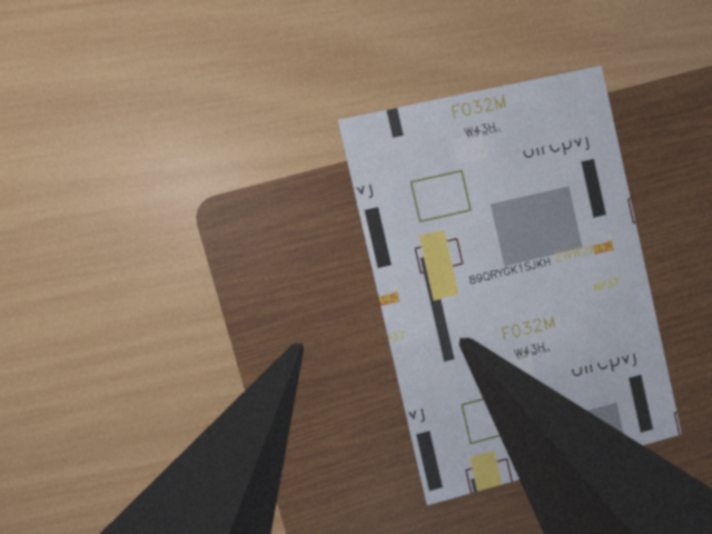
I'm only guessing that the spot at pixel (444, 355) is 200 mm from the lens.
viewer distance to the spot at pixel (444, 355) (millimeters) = 214
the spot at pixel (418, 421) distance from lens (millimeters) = 213
